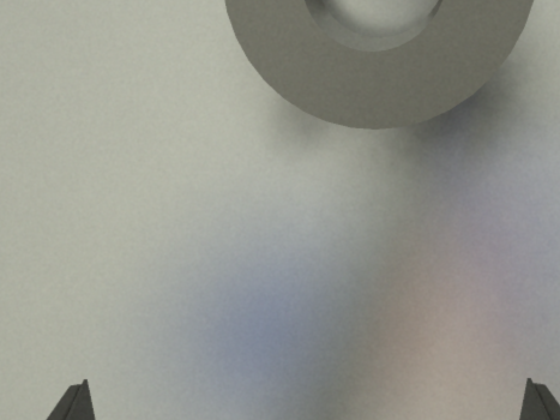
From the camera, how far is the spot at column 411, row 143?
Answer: Somewhere near 172 millimeters.
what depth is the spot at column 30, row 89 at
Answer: The camera is 192 millimeters from the spot at column 30, row 89.
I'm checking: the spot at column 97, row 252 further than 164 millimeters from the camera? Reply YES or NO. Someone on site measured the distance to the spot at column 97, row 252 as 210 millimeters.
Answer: YES
